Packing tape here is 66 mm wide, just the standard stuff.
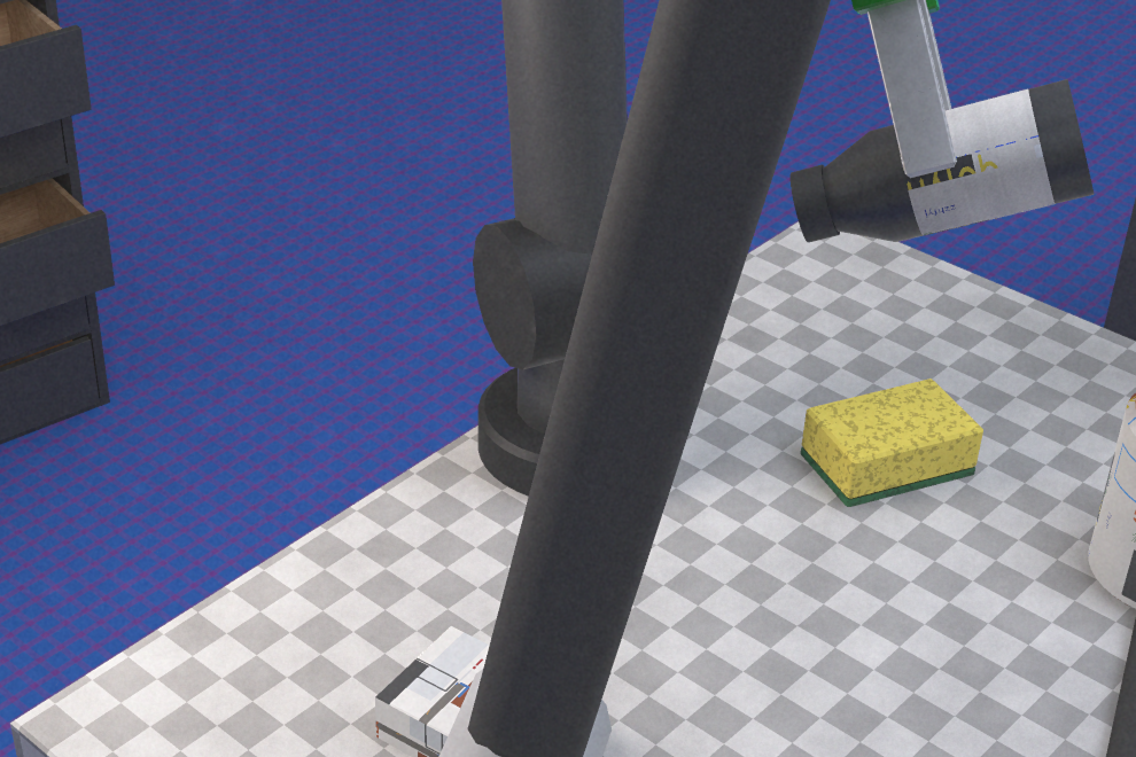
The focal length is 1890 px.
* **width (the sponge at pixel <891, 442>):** 67 mm
